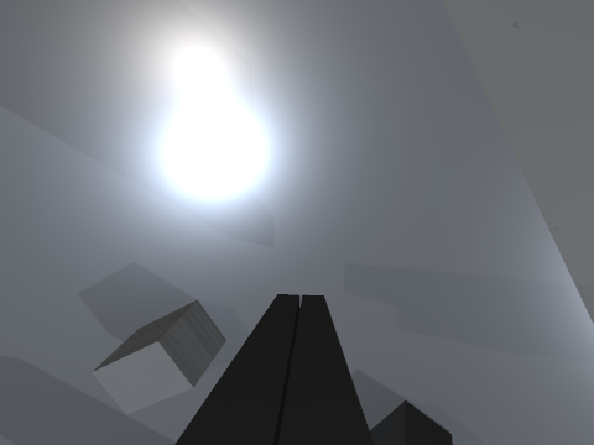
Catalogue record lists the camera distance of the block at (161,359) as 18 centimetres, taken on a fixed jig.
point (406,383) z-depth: 19 centimetres
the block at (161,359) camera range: 18 centimetres
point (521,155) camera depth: 15 centimetres
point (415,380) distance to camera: 19 centimetres
